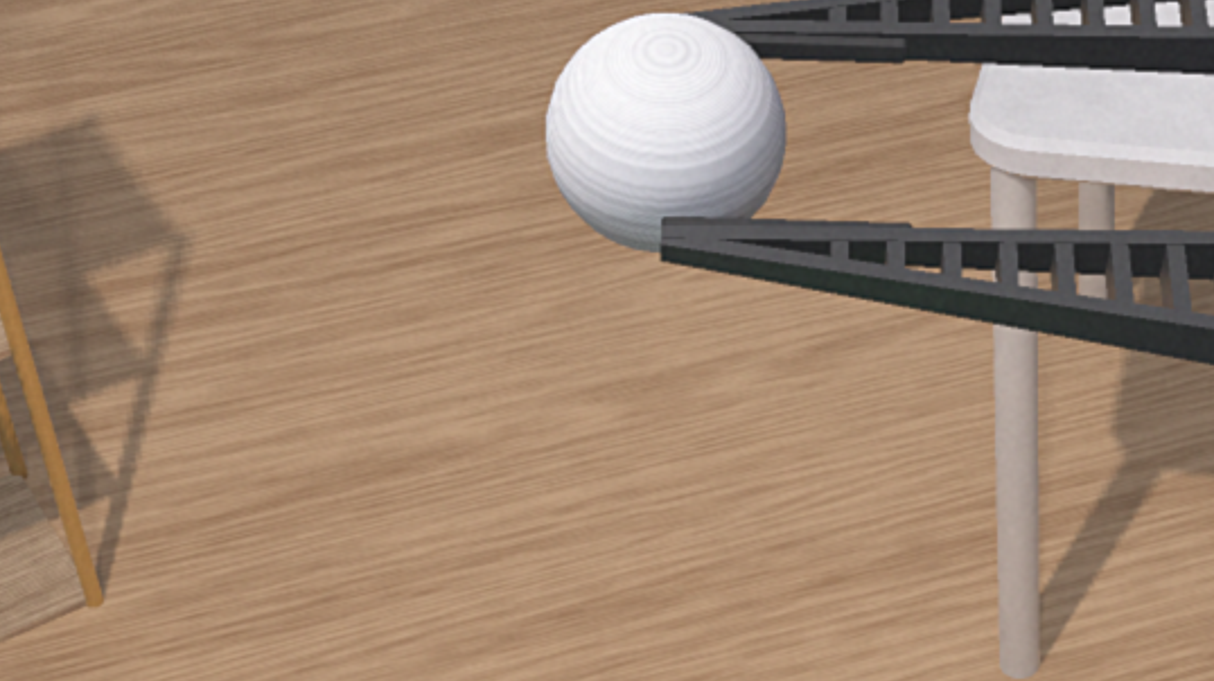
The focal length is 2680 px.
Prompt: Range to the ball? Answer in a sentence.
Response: Along the camera's viewing axis, the ball is 424 mm out.

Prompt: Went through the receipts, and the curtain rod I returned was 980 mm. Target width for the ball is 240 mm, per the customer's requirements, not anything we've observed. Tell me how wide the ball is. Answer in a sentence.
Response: The physical width of the ball comes out to 38 mm.

